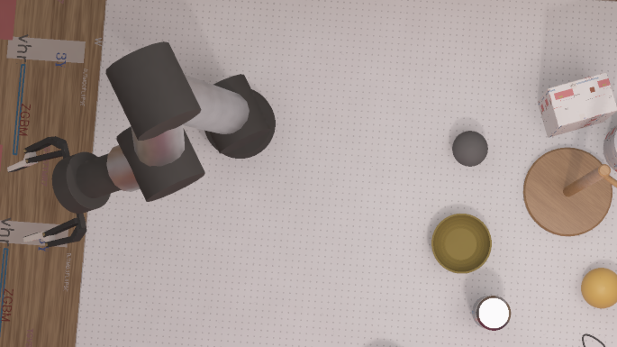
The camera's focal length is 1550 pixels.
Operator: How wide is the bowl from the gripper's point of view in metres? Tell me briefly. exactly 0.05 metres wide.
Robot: 0.05 m wide.
